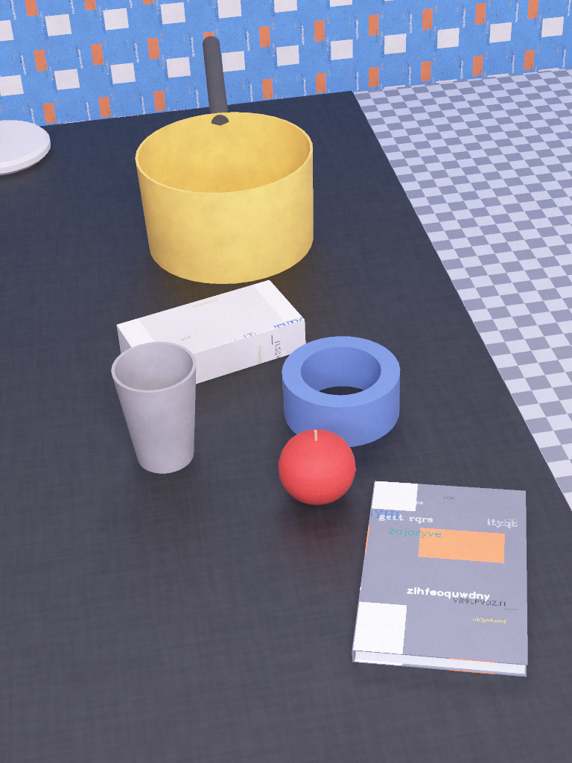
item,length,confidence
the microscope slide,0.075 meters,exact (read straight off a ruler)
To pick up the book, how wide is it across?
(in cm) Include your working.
Distance ~ 99.8 cm
Endpoints: (362, 569), (526, 583)
Size in the image = sqrt((526 - 362)**2 + (583 - 569)**2) = 165 px
Focal length ~ 1240 px
True size = distance * size in the image / focal length = 99.8 * 165 / 1240 = 13.3 cm
